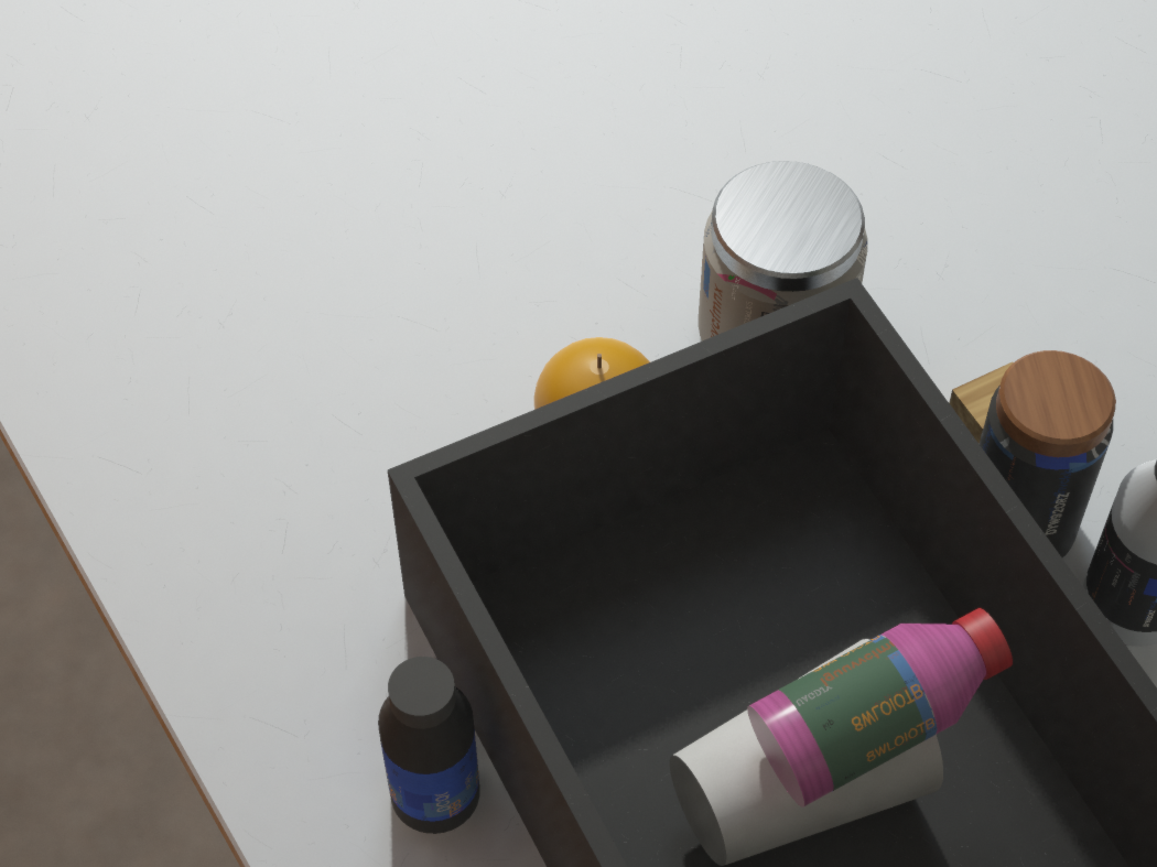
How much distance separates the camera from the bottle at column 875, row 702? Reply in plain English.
The depth at the bottle at column 875, row 702 is 953 mm.

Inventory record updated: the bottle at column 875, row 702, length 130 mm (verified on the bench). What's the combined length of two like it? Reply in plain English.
That comes to 260 mm.

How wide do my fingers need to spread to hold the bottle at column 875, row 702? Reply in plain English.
The width across the bottle at column 875, row 702 works out to 54 mm.

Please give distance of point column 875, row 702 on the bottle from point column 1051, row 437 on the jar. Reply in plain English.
The distance from point column 875, row 702 on the bottle to point column 1051, row 437 on the jar is 189 mm.

